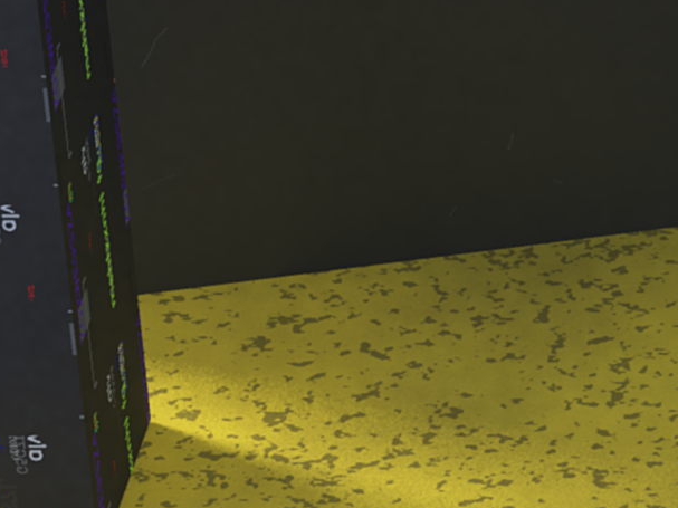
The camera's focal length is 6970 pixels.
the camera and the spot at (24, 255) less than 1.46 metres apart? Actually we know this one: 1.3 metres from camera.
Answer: yes
